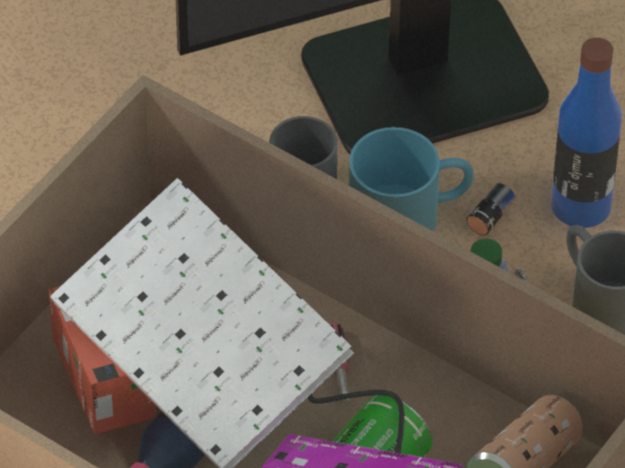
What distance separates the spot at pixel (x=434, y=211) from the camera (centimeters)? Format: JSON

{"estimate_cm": 345}

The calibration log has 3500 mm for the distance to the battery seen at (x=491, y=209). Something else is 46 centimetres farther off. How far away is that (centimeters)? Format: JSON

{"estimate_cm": 396}

